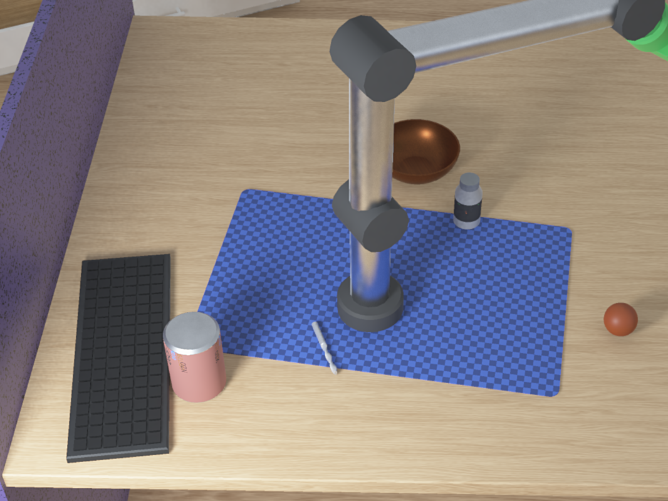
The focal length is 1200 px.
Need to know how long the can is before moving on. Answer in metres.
approx. 0.13 m
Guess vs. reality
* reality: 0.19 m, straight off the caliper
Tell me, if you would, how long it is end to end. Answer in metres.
0.19 m
